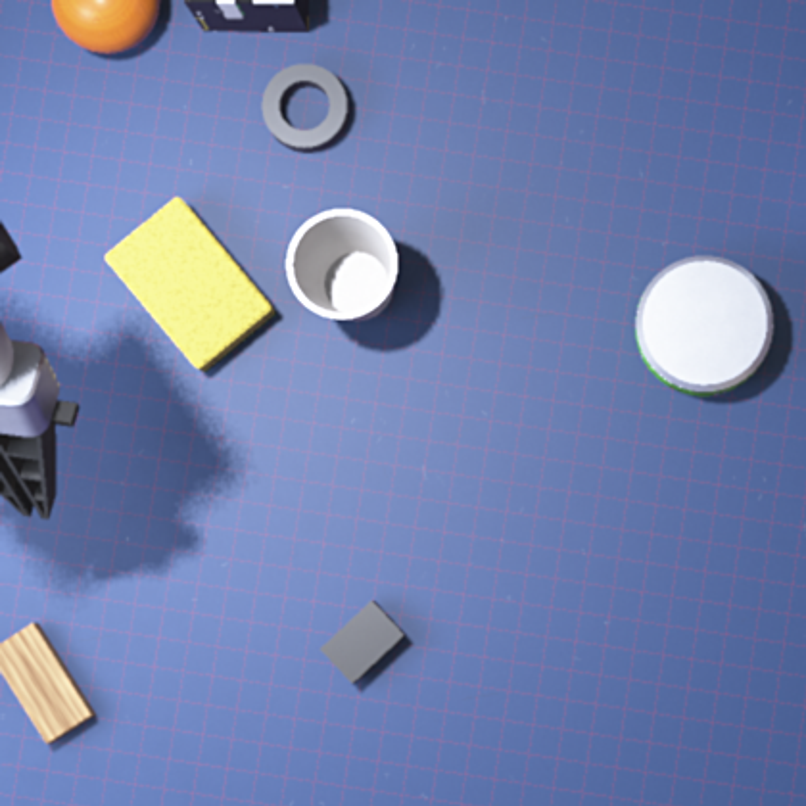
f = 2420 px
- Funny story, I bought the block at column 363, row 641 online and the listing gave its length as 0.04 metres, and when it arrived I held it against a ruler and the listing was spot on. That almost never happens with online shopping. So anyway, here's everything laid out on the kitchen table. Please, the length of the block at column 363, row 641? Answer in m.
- 0.04 metres
